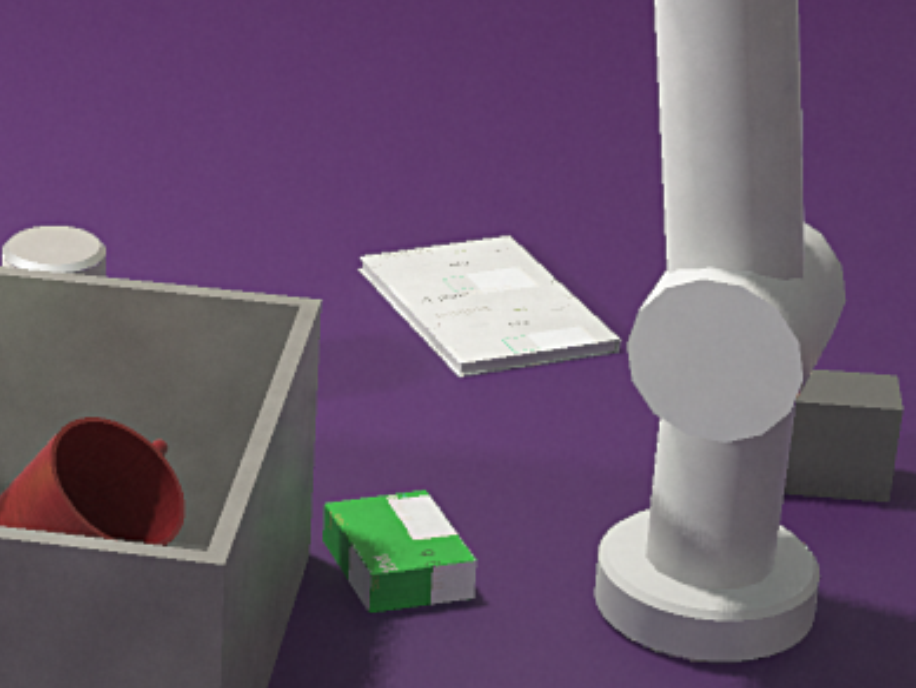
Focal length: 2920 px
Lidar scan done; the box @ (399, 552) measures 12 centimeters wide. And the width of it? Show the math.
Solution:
Physical span = 12.0 cm (given)
There's nothing to calculate: the width is 12.0 cm.
